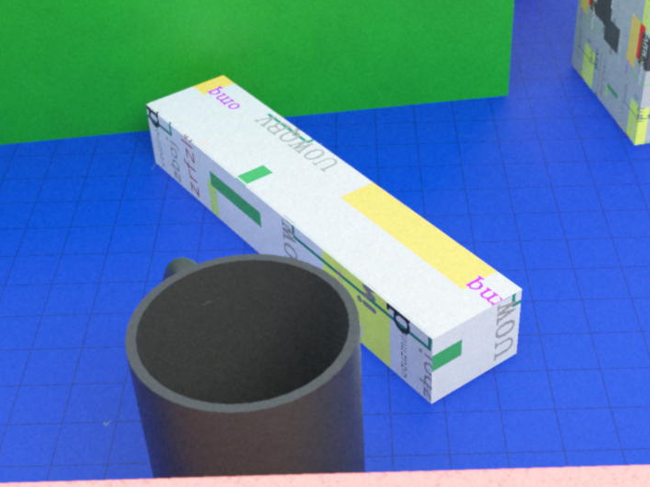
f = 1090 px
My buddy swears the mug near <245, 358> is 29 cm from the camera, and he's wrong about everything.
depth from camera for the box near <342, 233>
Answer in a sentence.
The distance from the camera to the box near <342, 233> is 44.1 cm.
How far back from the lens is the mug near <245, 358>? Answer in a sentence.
The mug near <245, 358> has a depth from the camera of 36.4 cm.
